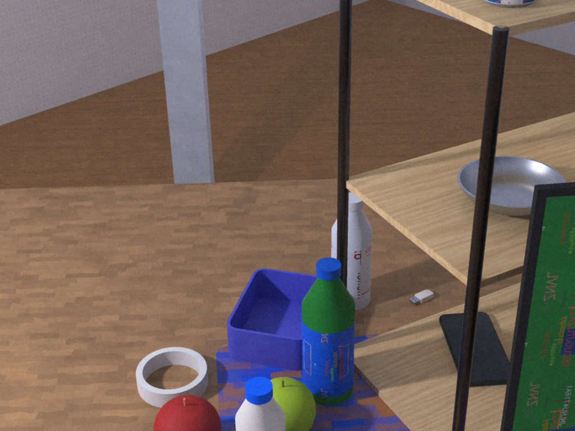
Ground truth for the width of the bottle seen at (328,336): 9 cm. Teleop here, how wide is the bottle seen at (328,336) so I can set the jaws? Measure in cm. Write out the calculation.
Actual size ≈ 9.0 cm (as stated)
So the width is 9.0 cm.
